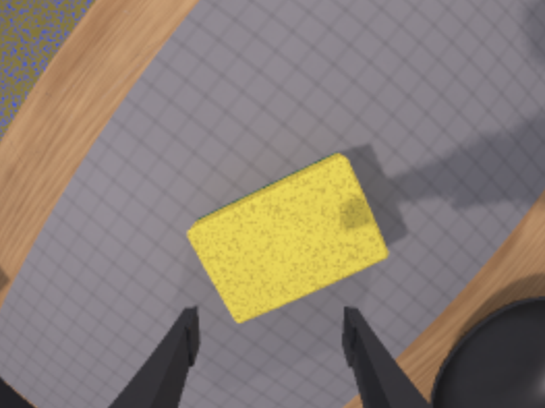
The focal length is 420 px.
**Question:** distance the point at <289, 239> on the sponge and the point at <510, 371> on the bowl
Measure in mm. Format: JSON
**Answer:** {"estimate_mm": 229}

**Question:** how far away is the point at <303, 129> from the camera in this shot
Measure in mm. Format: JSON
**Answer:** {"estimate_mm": 256}

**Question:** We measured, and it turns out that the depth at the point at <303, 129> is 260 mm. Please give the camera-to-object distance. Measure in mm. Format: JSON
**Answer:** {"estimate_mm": 260}

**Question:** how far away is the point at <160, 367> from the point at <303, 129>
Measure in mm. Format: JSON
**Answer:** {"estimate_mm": 187}

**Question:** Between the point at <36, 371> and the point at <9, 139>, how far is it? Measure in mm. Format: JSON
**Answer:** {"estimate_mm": 200}

